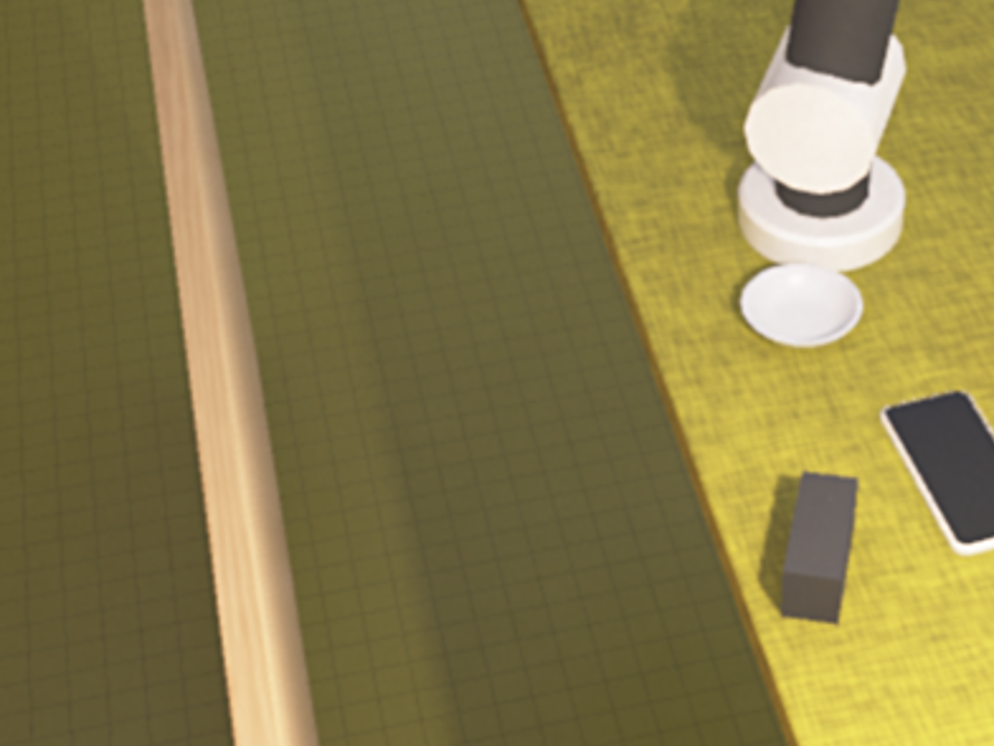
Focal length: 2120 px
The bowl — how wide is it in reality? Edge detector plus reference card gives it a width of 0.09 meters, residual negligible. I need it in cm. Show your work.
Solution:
True span ≈ 9.0 cm (as stated)
There's nothing to calculate: the width is 9.0 cm.
